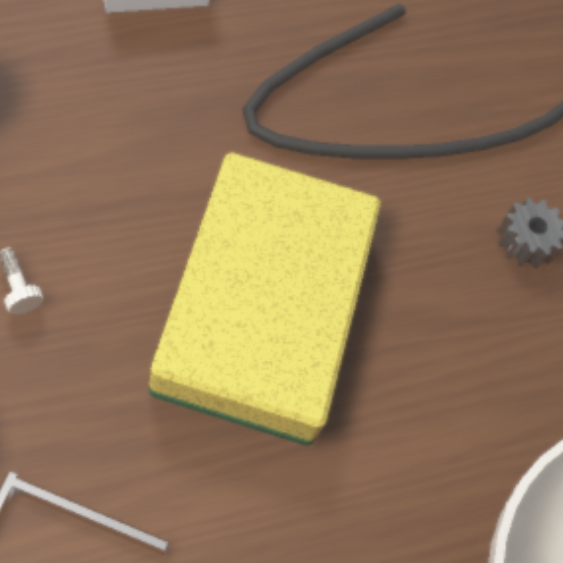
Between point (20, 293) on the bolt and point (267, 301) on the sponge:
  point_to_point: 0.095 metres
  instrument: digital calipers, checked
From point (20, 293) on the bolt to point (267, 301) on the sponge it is 0.095 metres.
